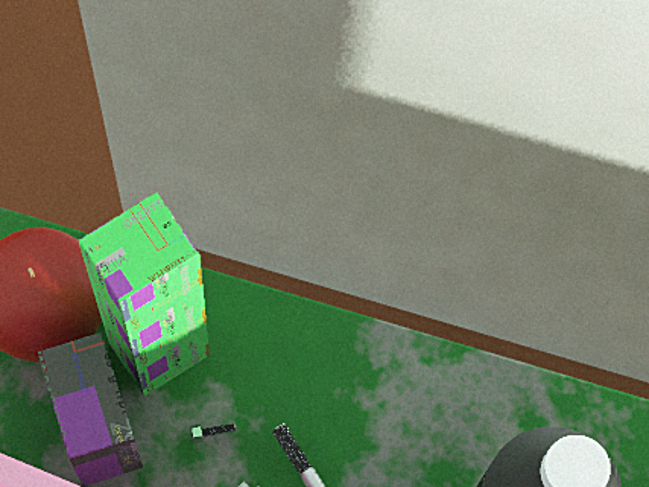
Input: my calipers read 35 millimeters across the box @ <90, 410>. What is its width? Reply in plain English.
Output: The true width of the box @ <90, 410> is 35 millimeters.
